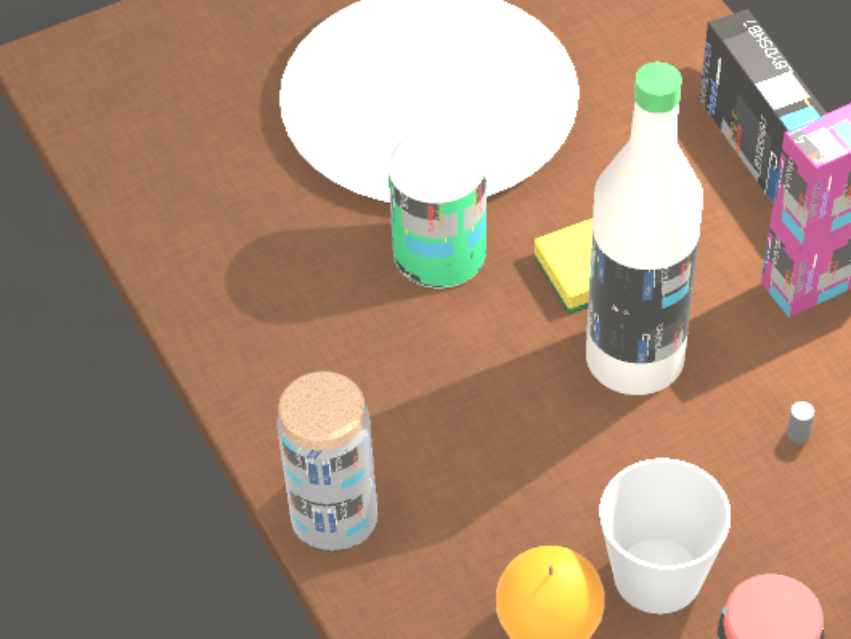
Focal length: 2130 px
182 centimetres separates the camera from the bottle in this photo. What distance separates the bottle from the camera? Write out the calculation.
Depth: about 182.0 cm (your figure)
No estimate is needed, so the answer is 182.0 cm.
